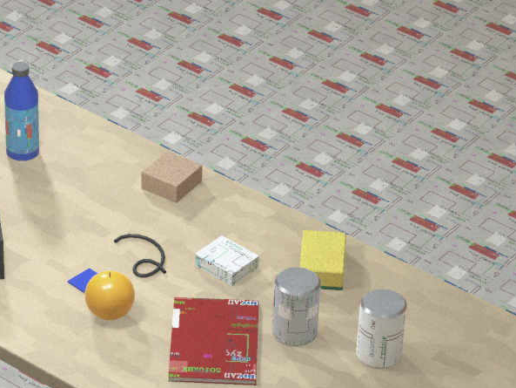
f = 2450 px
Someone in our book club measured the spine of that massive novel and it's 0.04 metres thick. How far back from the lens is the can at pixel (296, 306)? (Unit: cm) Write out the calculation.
Real span ≈ 12.6 cm
Opposite edges: (293, 345), (298, 268)
Span in pixels = √((298 − 293)² + (345 − 268)²) = 77 px
Depth = focal length × real span / span in pixels = 2450 × 12.6 / 77 = 400.9 cm
